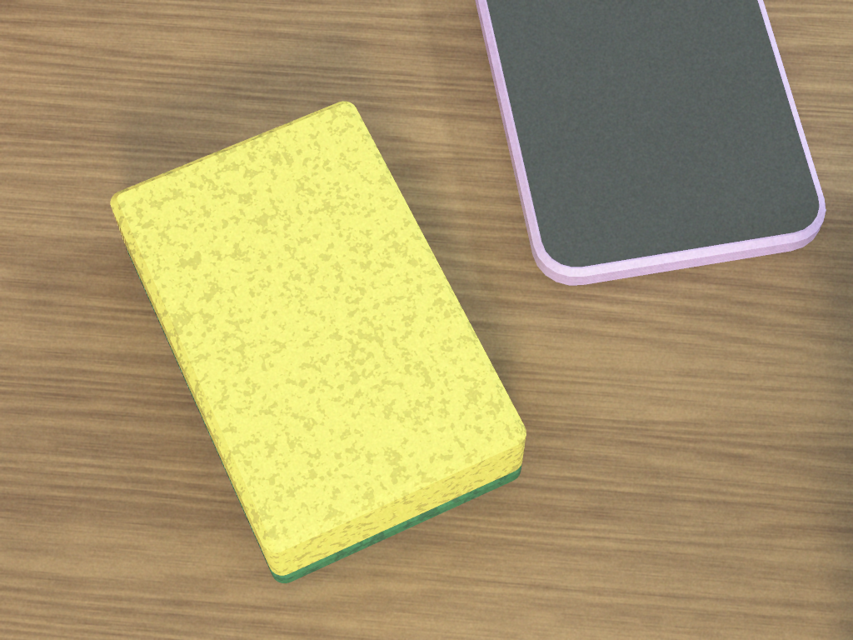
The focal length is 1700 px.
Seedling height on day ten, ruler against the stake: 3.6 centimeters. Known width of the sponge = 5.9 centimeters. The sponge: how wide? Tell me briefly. That's given as 5.9 centimeters.
